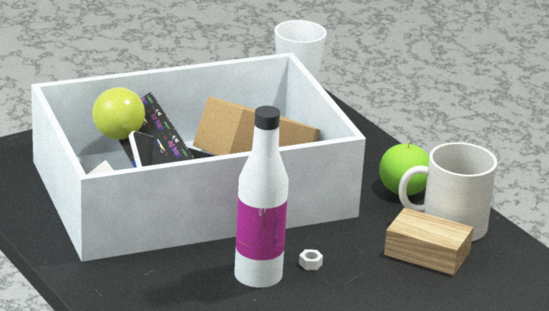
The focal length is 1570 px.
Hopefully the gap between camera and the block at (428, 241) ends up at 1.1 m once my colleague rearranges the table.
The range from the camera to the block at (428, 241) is 1.99 m.
